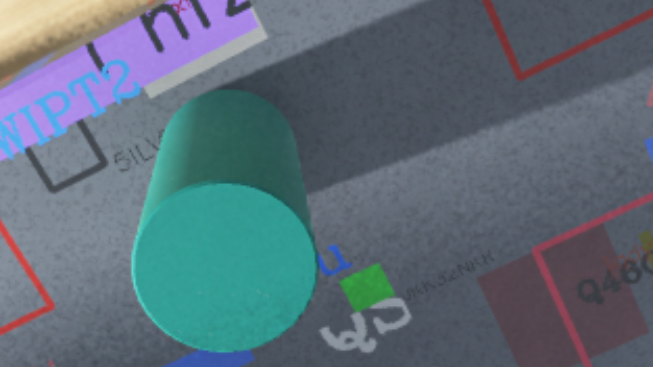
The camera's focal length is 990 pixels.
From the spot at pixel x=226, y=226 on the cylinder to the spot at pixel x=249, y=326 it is 2.2 centimetres.
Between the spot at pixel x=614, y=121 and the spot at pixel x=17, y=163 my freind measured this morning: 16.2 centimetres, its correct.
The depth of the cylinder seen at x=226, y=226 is 19.2 centimetres.
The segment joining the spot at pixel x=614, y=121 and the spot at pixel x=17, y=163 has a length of 16.2 centimetres.
